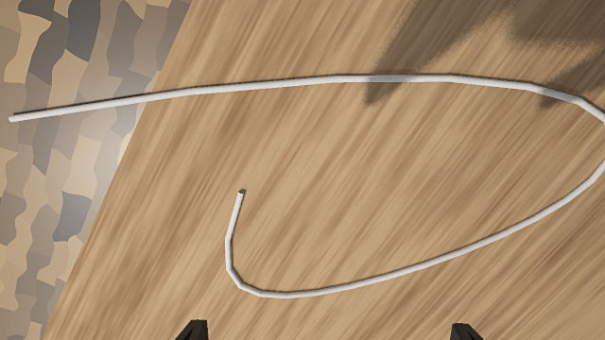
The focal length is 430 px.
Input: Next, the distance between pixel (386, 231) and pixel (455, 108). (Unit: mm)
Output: I'd say 70 mm.
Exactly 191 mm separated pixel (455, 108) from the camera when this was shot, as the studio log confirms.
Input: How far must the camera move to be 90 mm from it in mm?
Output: It works out to 101 mm.
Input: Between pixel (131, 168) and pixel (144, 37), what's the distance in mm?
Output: I get 63 mm.
